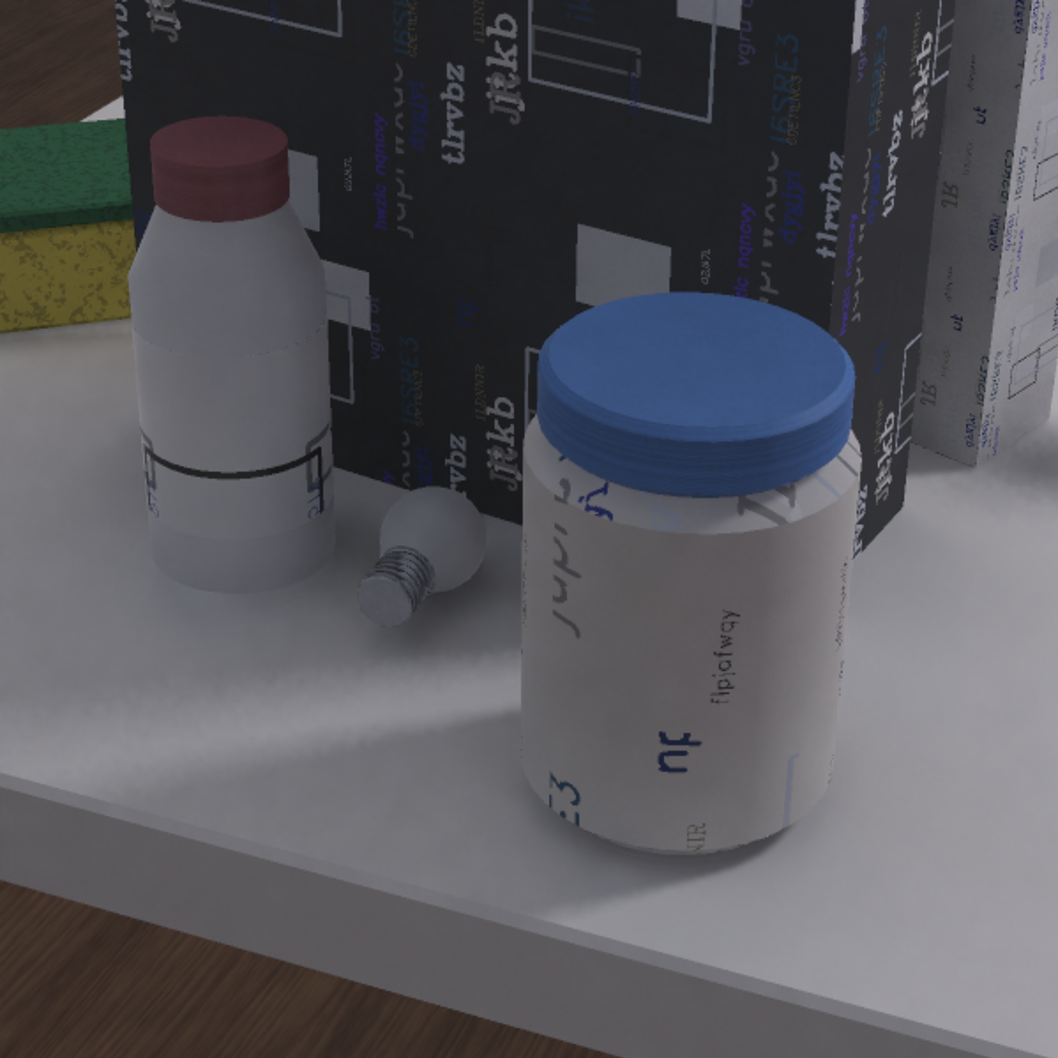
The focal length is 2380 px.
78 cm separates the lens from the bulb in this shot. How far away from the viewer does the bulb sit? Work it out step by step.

Distance ≈ 78.0 cm (from the question)
There's nothing to calculate: the depth is 78.0 cm.
